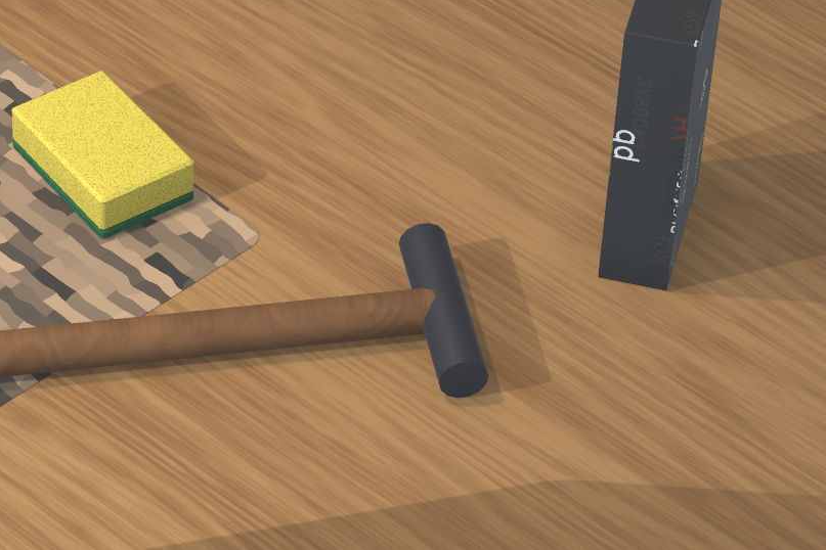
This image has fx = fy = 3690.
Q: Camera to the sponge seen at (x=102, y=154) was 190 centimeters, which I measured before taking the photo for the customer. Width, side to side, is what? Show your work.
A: Distance from the camera = 190.0 cm (from the question)
Opposite edges: (60, 196), (143, 112)
Size in pixels = sqrt((143 - 60)^2 + (196 - 112)^2) = 118 px
Actual size = distance from the camera * size in pixels / focal length = 190.0 * 118 / 3690 = 6.1 cm
